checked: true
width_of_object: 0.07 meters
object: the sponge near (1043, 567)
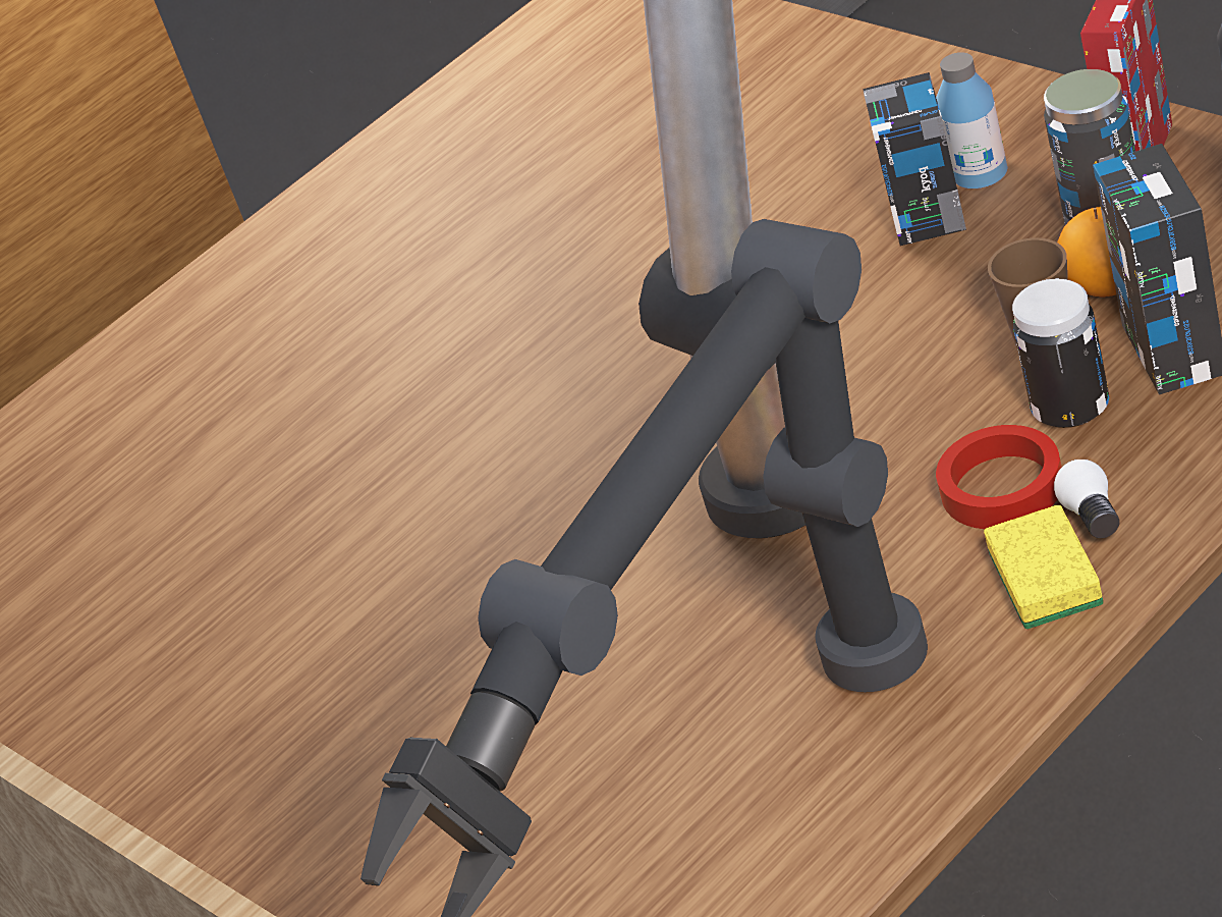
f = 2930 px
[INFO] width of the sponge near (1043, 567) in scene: 0.07 meters
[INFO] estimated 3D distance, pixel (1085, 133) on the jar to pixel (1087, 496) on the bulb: 0.39 meters
